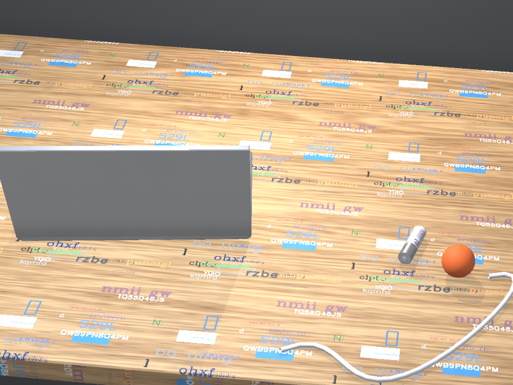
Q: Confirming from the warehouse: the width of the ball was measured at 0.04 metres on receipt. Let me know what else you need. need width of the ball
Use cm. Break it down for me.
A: Physical size ≈ 4.0 cm, as given
There's nothing to calculate: the width is 4.0 cm.
